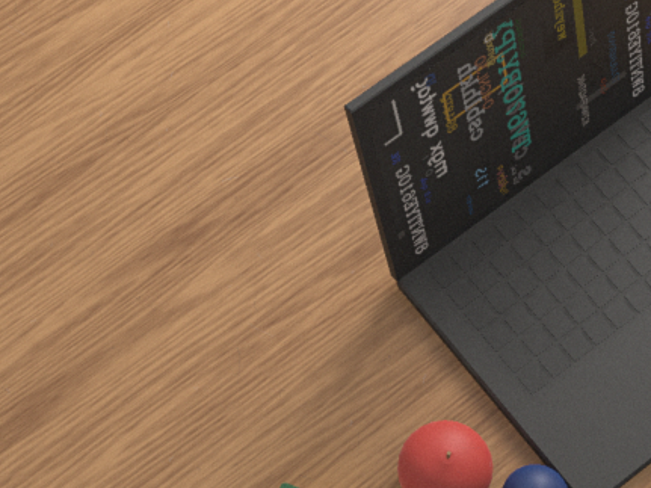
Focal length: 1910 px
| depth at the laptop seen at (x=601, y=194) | 1.33 m. |
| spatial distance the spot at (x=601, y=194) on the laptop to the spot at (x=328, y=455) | 0.27 m. |
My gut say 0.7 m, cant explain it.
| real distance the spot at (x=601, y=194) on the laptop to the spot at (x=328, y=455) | 0.27 m. |
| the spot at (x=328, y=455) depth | 1.28 m. |
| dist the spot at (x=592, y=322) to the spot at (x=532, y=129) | 0.14 m. |
